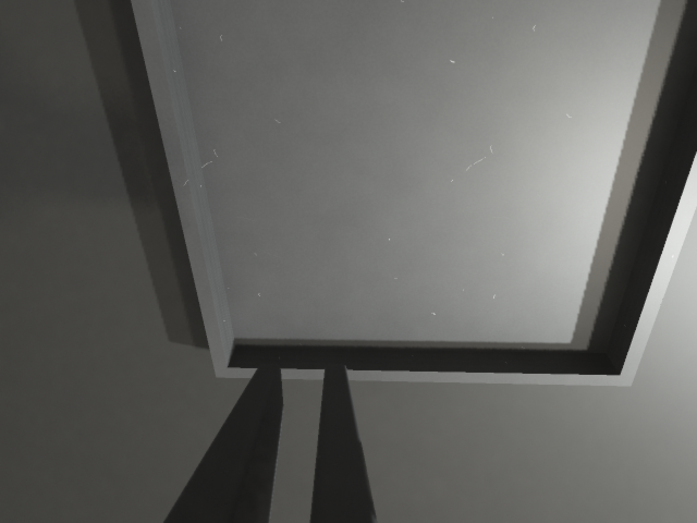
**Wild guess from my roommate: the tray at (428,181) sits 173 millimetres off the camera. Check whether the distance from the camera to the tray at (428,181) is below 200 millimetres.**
yes

